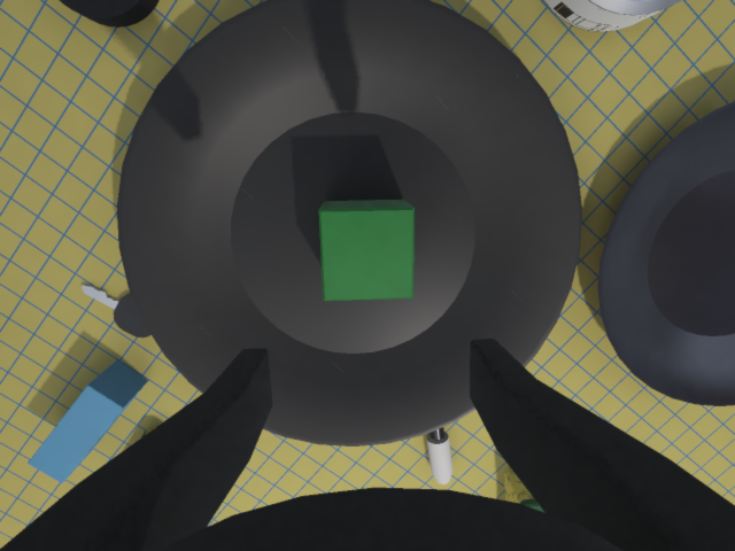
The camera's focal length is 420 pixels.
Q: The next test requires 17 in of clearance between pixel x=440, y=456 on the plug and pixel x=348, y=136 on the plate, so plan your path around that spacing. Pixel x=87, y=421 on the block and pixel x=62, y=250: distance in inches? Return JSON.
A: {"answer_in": 3.9}
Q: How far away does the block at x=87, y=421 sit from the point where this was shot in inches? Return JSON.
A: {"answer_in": 9.5}
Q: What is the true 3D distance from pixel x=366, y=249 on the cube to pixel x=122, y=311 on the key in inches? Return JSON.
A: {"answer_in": 6.3}
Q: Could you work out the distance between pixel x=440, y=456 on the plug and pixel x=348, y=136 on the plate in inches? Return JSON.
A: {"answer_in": 8.1}
